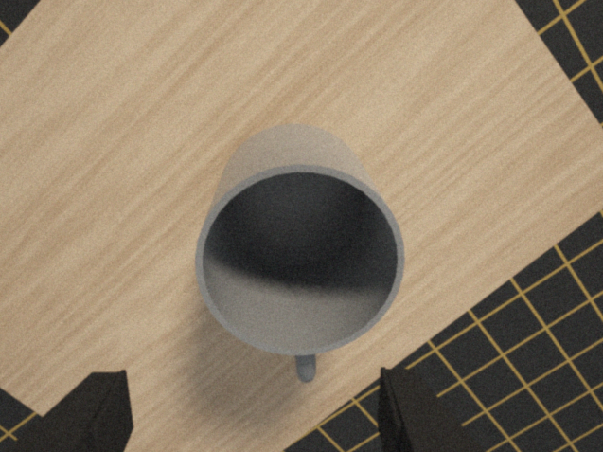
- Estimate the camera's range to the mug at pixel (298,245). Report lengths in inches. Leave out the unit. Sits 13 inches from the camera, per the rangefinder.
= 13
